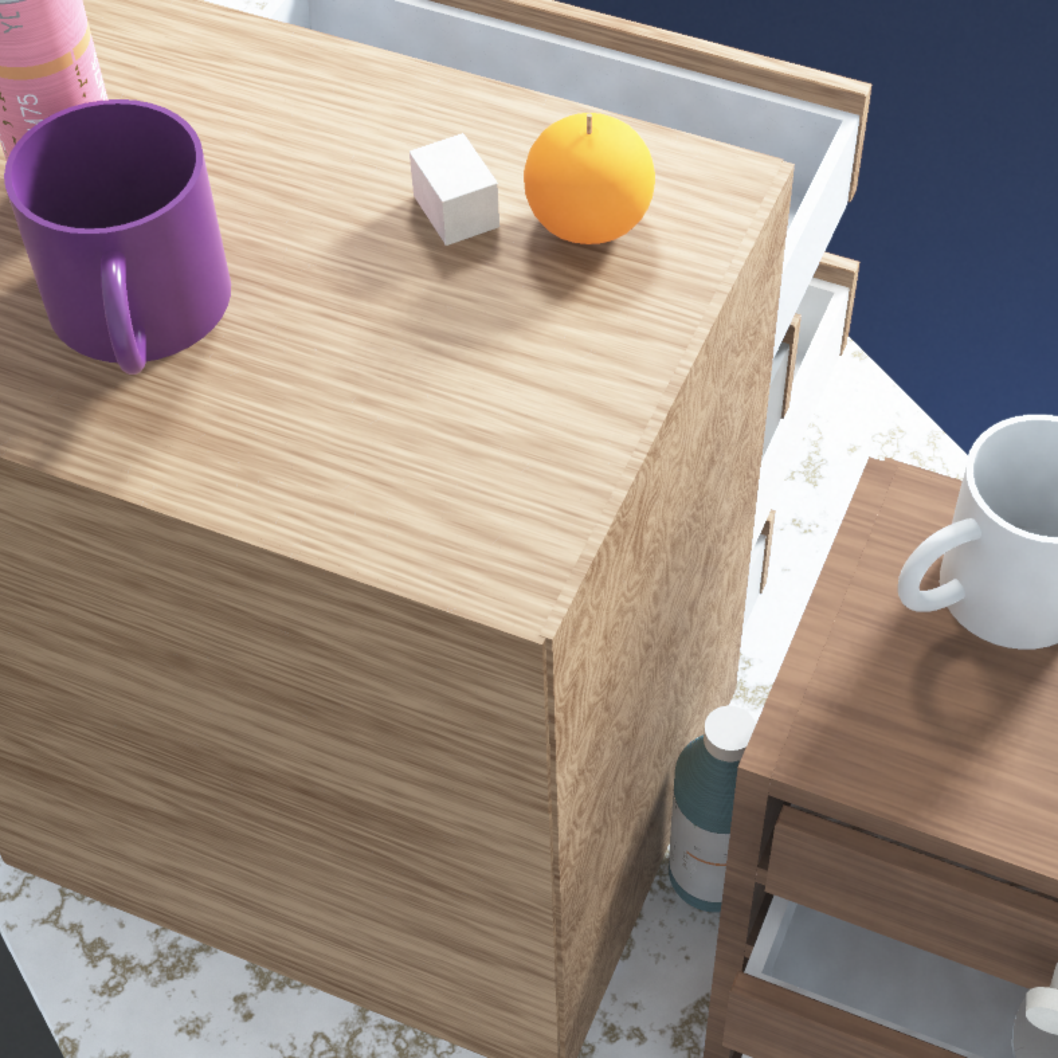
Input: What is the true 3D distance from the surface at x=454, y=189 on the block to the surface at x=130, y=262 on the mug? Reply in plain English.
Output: They're about 6.2 in apart.
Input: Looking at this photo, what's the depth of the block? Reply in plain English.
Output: 35.2 in from the camera.
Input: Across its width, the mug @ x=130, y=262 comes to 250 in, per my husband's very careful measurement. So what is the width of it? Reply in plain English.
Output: It looks closer to 3.2 in, so I'd double-check that 250 in.
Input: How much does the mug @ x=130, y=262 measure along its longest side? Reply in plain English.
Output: That's around 4.6 in.
